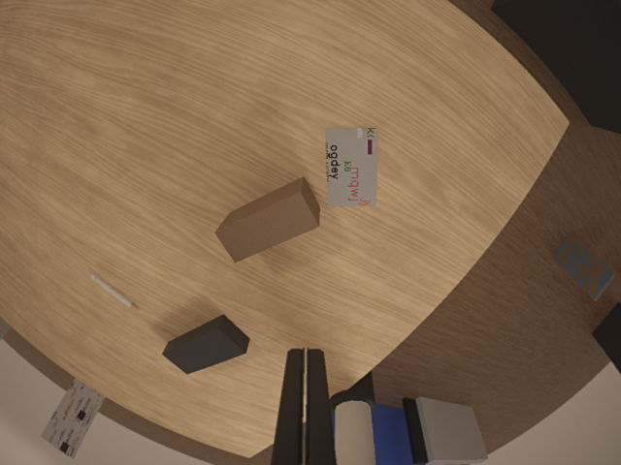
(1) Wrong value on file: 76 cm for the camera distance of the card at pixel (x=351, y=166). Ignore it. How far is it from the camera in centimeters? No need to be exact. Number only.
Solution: 29
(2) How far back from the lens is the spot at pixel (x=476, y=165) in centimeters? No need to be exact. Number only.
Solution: 28
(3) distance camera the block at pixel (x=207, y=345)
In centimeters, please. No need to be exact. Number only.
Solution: 39
